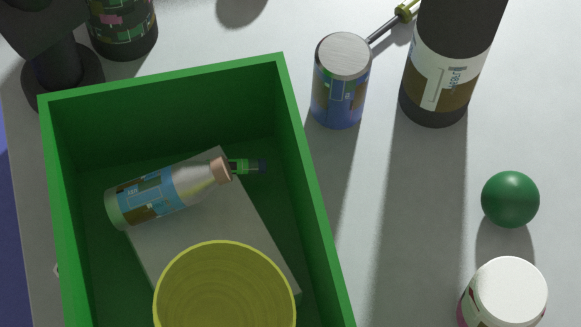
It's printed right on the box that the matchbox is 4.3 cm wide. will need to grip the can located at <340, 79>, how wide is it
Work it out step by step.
Depth ≈ 105.6 cm
Endpoints: (312, 76), (367, 85)
Apparent size = √((367 − 312)² + (85 − 76)²) = 56 px
Focal length ≈ 920 px
Actual size = depth × apparent size ÷ focal length = 105.6 × 56 ÷ 920 = 6.4 cm
